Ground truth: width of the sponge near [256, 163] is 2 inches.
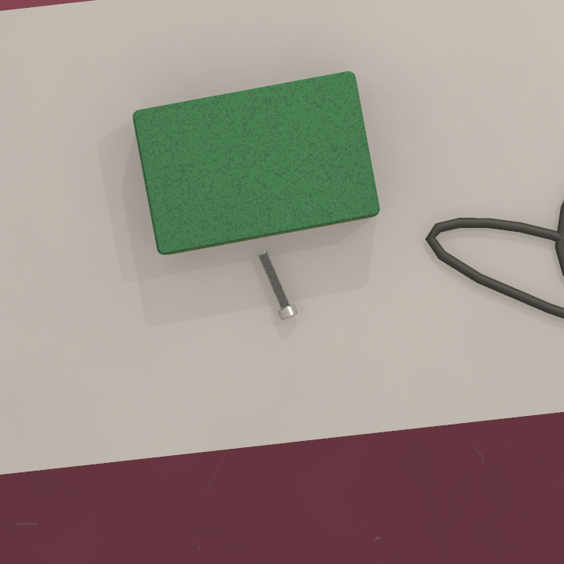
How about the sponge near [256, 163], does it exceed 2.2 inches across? No
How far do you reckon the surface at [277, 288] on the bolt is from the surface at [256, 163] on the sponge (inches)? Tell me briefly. Straight line: 1.8 inches.
